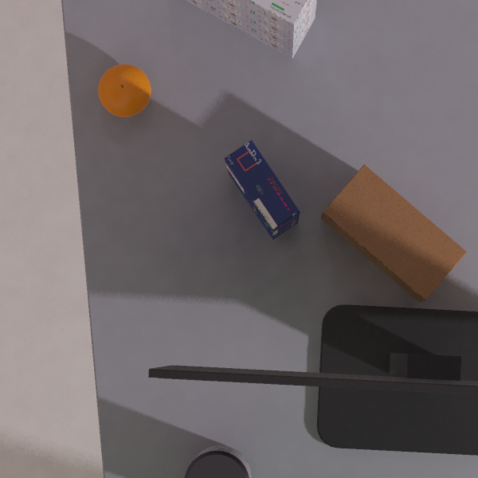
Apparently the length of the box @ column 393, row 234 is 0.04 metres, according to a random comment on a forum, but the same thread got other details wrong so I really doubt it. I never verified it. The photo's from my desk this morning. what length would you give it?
0.15 metres
